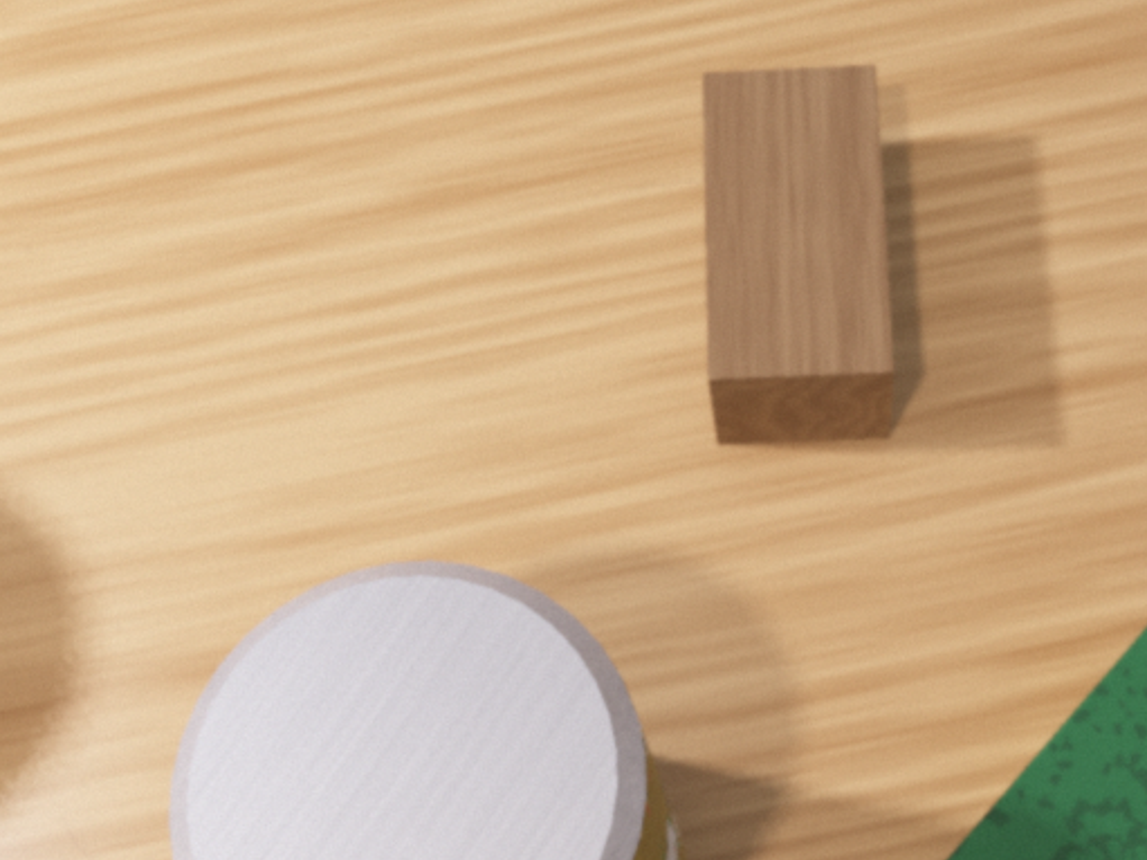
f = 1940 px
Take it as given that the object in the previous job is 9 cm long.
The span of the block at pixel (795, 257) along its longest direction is 8 cm.
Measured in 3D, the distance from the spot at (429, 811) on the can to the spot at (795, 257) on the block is 16 cm.
